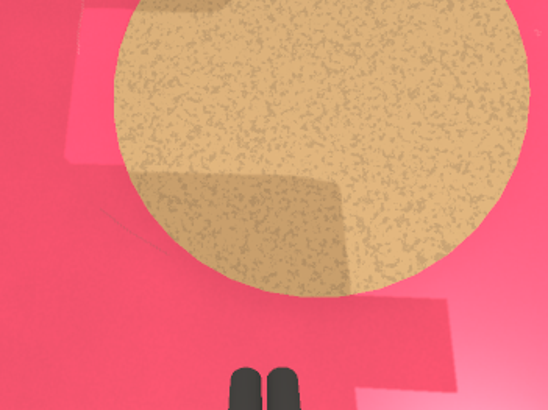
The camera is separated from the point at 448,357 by 12 cm.
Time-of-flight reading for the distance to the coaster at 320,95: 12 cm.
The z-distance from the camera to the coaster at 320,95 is 12 cm.
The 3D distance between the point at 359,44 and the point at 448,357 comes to 6 cm.
